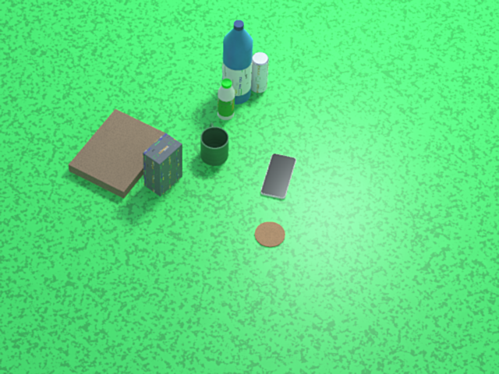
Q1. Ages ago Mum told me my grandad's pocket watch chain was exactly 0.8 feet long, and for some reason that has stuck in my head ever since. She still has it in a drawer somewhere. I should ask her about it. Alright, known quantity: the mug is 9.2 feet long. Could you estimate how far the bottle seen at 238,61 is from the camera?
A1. approximately 15 feet

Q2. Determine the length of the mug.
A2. Roughly 0.4 feet. The 9.2 feet figure must have the wrong number or unit.

